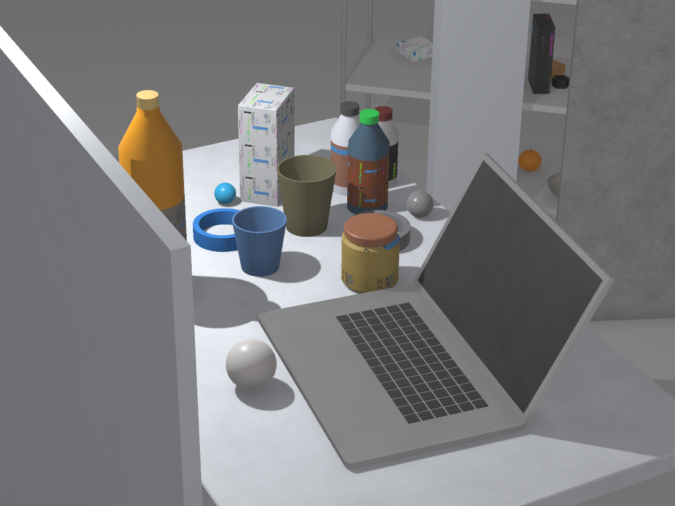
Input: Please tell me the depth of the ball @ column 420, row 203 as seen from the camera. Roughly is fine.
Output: 2.4 meters.
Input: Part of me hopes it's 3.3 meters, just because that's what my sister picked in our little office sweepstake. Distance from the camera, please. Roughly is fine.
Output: Maybe 2.4 meters.
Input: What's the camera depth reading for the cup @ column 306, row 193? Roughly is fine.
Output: It's roughly 2.3 meters from the lens.
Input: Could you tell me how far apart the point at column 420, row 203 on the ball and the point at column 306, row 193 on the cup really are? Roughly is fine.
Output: Straight line: 0.2 meters.
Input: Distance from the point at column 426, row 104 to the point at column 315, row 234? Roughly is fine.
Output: The distance is about 2.1 meters.
